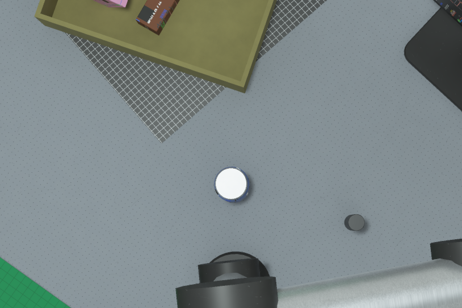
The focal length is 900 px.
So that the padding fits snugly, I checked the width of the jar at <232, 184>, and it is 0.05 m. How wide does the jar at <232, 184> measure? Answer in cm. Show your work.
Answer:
Real size ≈ 5.0 cm (from the question)
So the width is 5.0 cm.
